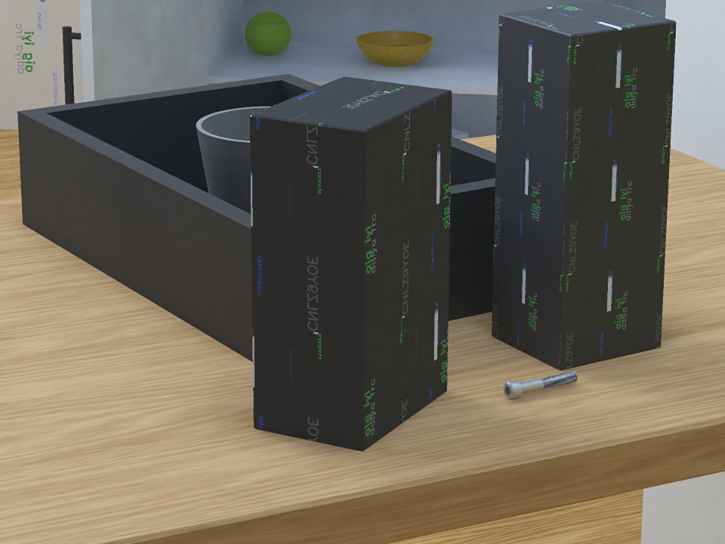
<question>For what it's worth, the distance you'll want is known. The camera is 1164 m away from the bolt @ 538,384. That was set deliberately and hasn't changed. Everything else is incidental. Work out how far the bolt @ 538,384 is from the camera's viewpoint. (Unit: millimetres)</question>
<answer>That 1164 m doesn't fit this picture. I'd estimate 1164 millimeters.</answer>
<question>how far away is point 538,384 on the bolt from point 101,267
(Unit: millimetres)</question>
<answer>roughly 321 millimeters</answer>
